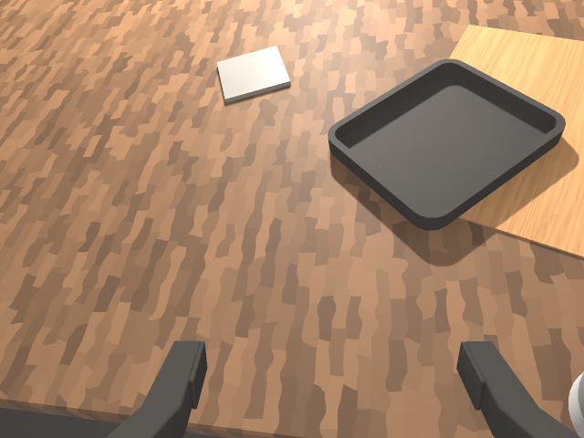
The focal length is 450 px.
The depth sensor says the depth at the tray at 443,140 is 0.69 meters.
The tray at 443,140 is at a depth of 0.69 meters.
